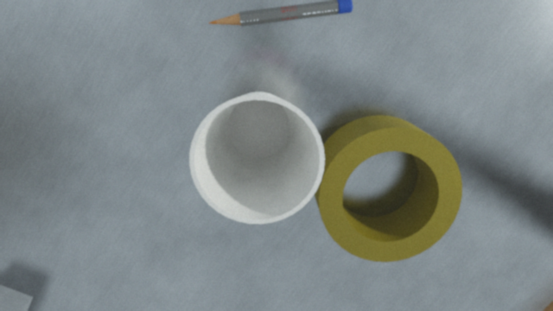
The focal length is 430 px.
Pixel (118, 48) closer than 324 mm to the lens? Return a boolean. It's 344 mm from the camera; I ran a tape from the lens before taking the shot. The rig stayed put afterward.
false
